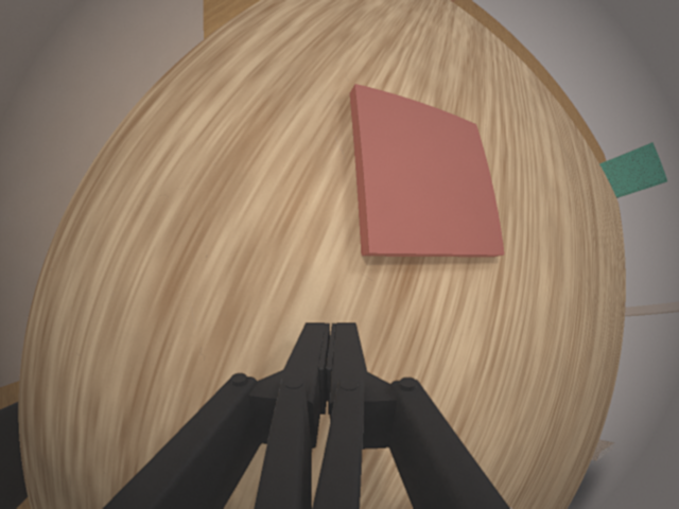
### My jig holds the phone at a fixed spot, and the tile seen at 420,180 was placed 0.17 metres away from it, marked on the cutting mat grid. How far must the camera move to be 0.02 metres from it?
0.15 metres

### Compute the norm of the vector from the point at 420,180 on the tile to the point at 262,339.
0.141 metres

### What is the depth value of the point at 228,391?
0.069 metres

